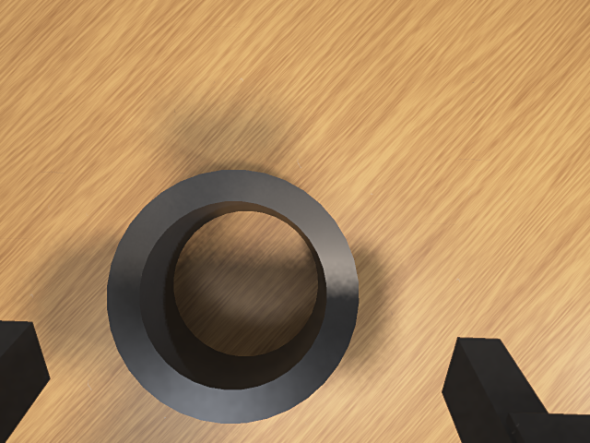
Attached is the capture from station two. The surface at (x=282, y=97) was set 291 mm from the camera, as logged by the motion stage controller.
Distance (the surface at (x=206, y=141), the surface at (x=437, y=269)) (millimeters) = 191
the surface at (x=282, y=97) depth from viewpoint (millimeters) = 291
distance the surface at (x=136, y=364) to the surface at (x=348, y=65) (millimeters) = 242
